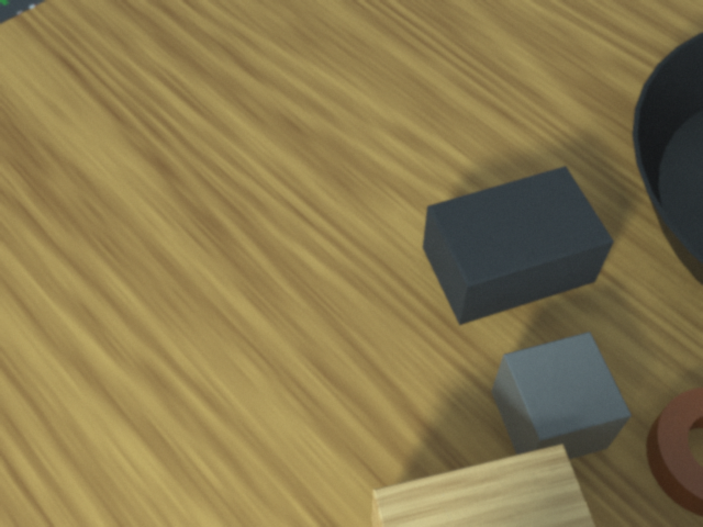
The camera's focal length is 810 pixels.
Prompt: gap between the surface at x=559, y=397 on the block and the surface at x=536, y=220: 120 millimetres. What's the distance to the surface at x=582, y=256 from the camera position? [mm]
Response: 502 millimeters

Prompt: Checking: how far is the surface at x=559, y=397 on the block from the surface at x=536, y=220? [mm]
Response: 120 millimeters

